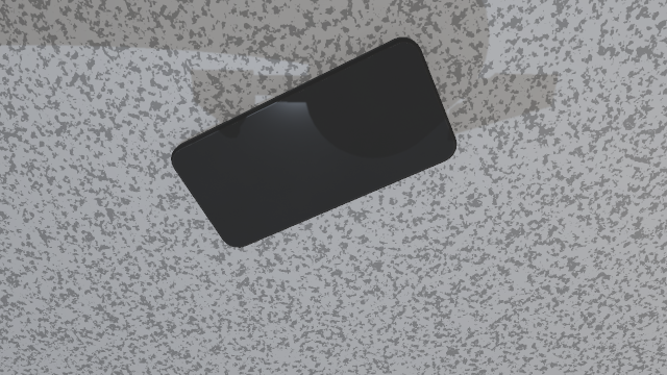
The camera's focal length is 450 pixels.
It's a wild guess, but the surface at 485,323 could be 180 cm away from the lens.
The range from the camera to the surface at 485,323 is 31 cm.
